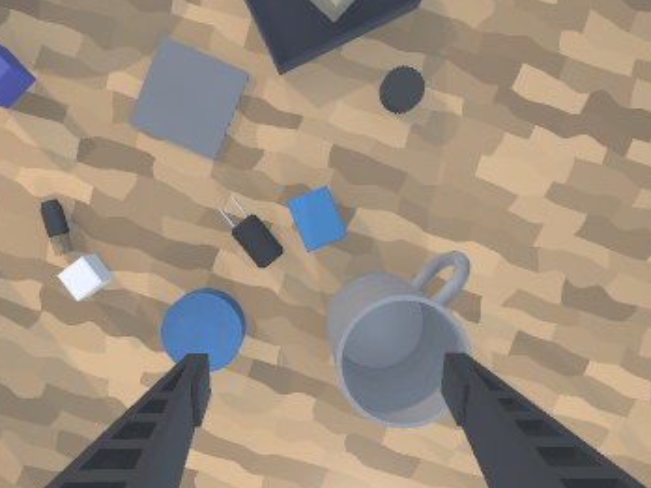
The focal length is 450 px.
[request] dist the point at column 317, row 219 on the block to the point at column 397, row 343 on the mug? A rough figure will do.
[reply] 12 centimeters
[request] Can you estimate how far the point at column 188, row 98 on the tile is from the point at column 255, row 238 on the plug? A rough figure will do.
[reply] 12 centimeters
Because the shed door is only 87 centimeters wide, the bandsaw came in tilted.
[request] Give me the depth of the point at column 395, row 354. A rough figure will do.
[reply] 36 centimeters
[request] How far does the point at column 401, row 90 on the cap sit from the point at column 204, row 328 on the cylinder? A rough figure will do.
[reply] 23 centimeters
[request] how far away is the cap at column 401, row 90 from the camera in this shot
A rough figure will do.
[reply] 33 centimeters
